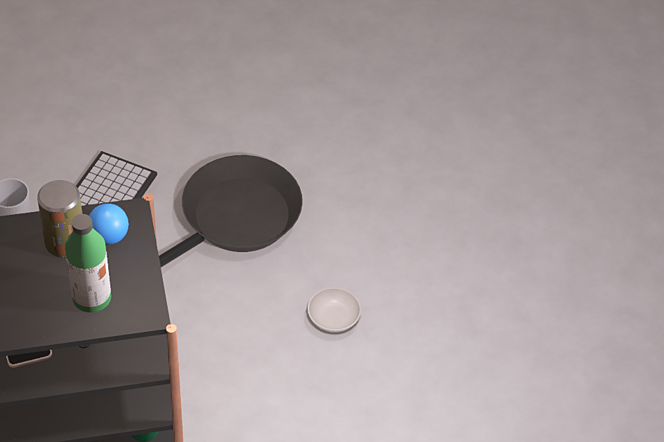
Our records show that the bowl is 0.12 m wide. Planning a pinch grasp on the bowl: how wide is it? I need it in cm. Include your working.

True span = 12.0 cm (your figure)
So the width is 12.0 cm.
